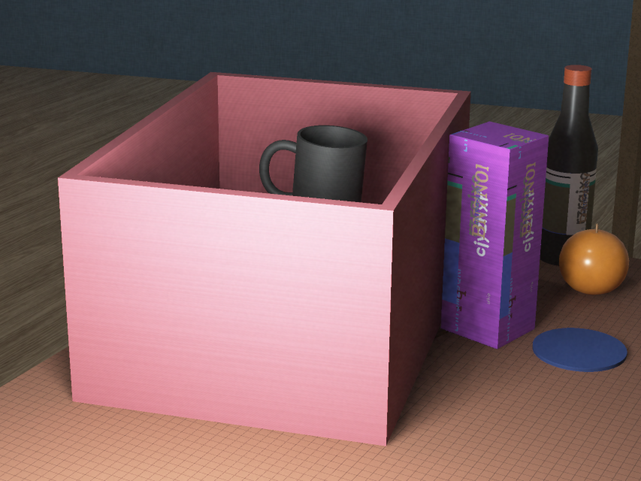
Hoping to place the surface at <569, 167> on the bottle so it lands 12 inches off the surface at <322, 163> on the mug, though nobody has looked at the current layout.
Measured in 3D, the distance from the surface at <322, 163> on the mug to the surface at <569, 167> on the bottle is 14.6 inches.
